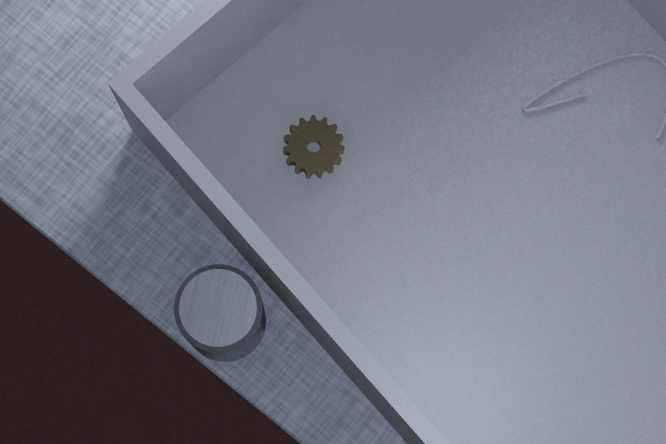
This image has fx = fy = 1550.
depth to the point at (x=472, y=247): 50.5 in
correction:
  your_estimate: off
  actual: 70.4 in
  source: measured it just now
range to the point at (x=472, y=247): 70.4 in
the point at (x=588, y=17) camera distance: 72.1 in
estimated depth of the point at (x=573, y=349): 69.8 in
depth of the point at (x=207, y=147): 70.8 in
